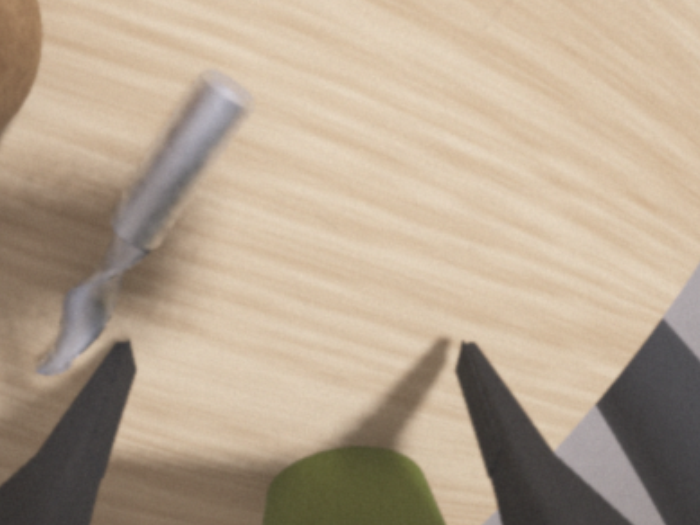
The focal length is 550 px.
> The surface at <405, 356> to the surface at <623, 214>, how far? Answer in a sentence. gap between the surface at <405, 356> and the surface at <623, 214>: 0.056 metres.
Going straight from the surface at <405, 356> to the surface at <623, 214> covers 0.056 metres.
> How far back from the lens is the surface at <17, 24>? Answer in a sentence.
The surface at <17, 24> sits 0.064 metres from the camera.
